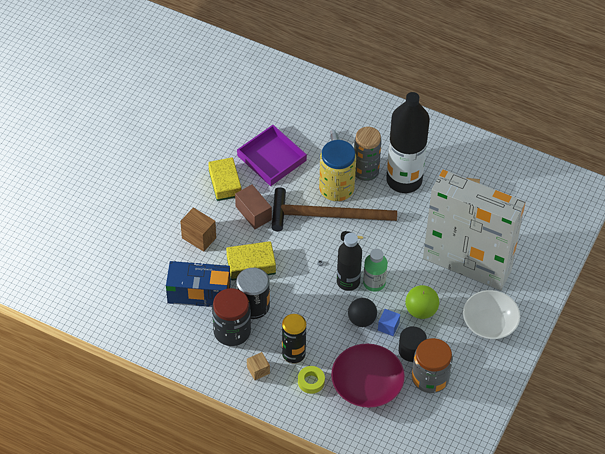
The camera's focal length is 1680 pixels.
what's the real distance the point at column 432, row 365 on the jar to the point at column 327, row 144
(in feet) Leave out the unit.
2
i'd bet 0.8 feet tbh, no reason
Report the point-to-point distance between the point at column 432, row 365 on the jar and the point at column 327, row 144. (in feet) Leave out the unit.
2
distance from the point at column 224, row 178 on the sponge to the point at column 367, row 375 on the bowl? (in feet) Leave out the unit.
2
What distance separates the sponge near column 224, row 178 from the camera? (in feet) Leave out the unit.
13.1
